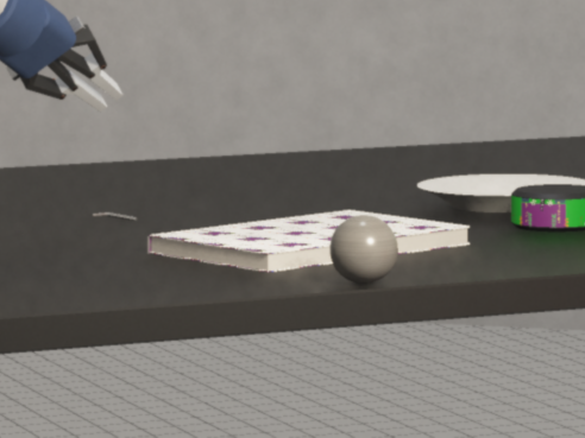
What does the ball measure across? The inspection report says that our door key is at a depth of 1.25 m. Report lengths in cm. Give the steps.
Distance from the camera ≈ 268.7 cm
Edge pixels: (329, 249), (397, 249)
Size in pixels = 397 - 329 = 68 px
Focal length ≈ 3280 px
Real size = distance from the camera * size in pixels / focal length = 268.7 * 68 / 3280 = 5.6 cm
